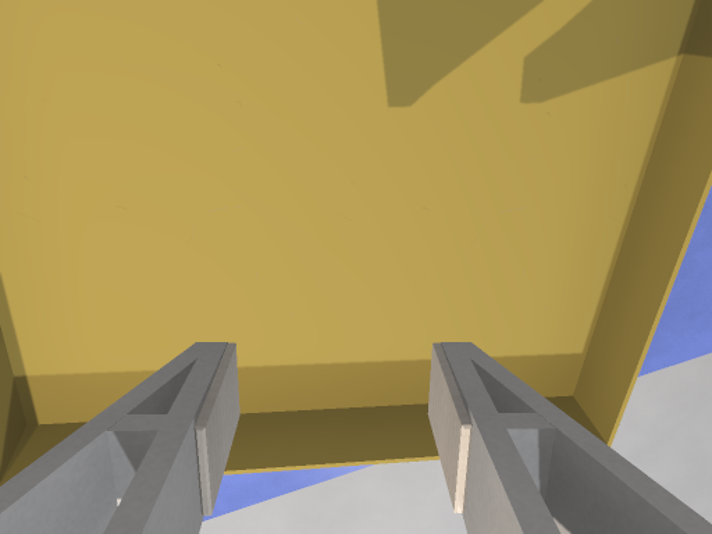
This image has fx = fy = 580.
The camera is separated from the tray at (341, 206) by 0.245m.
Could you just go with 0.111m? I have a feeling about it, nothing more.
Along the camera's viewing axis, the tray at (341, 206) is 0.245m out.
